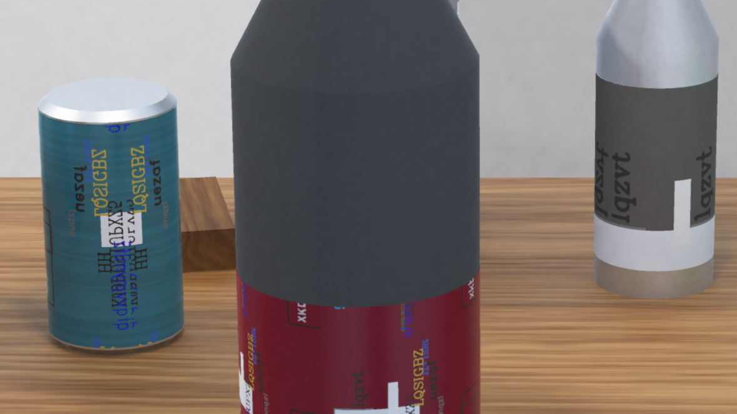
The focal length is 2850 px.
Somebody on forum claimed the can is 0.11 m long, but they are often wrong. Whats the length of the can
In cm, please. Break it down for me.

Distance ≈ 137.3 cm
Opposite edges: (106, 78), (116, 354)
Apparent size = sqrt((116 - 106)^2 + (354 - 78)^2) = 276 px
True size = distance * apparent size / focal length = 137.3 * 276 / 2850 = 13.3 cm
